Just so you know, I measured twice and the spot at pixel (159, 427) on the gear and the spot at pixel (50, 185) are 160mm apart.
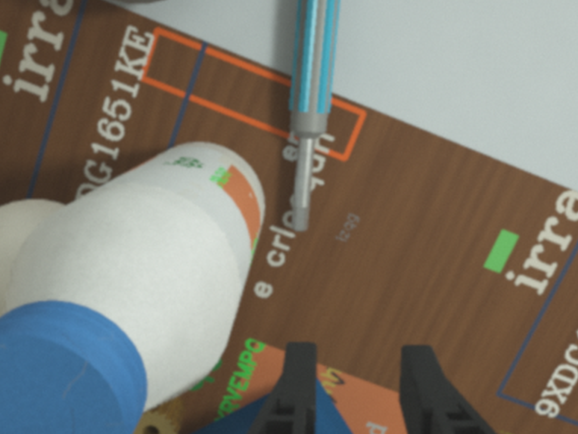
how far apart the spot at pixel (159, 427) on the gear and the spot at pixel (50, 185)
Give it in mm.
160mm.
